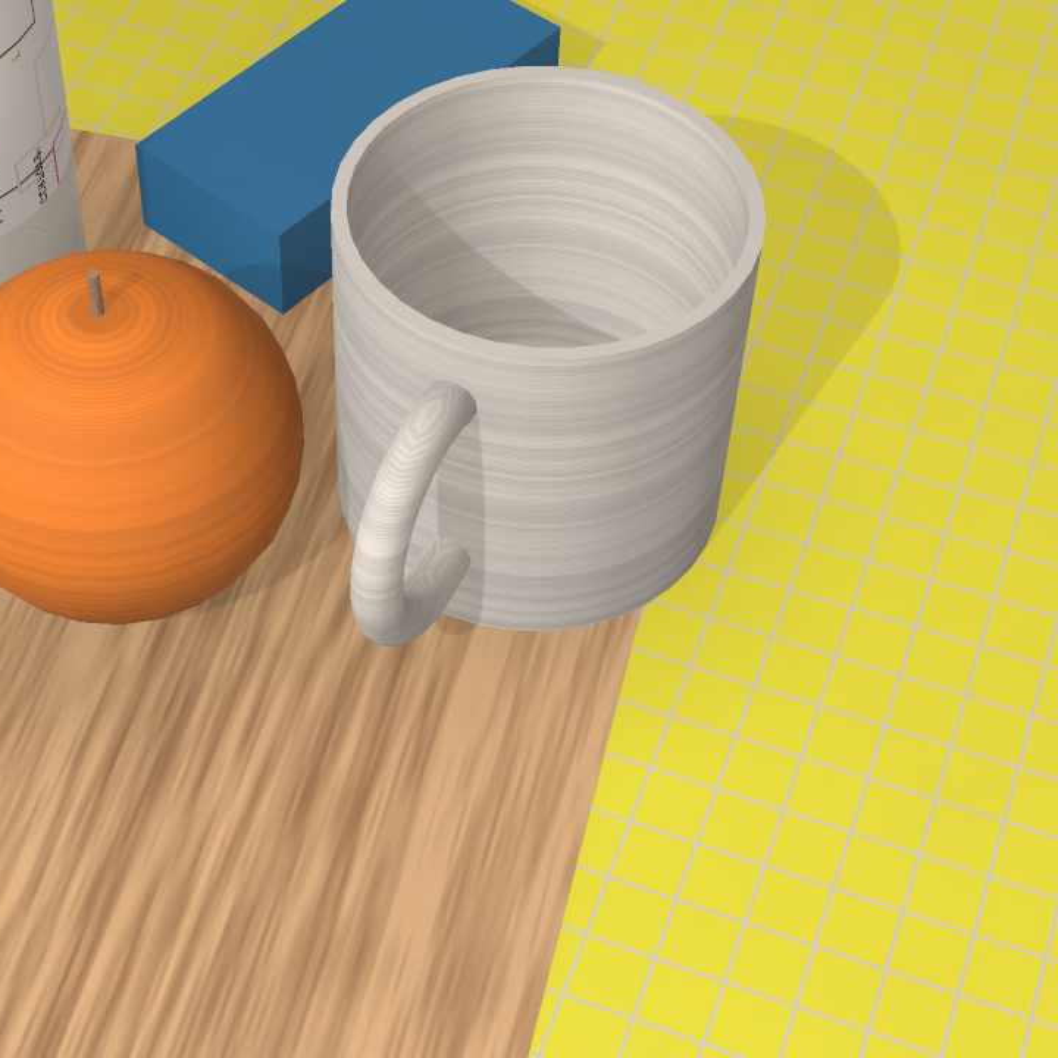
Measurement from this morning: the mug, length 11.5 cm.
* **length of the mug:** 11.5 cm.
